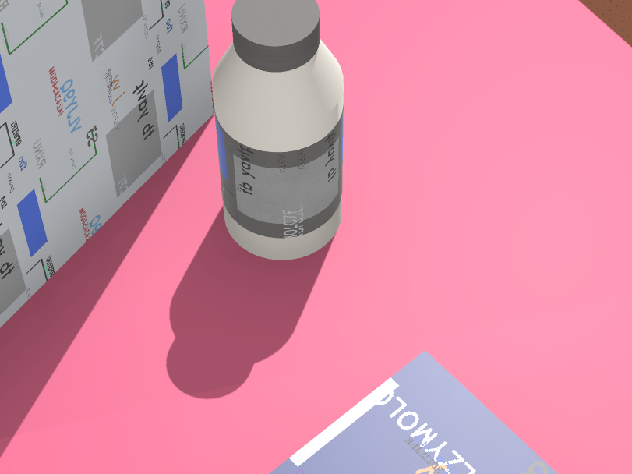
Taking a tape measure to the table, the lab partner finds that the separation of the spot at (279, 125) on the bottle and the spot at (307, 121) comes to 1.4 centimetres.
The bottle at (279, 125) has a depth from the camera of 74.5 centimetres.
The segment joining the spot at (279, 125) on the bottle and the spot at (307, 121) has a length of 1.4 centimetres.
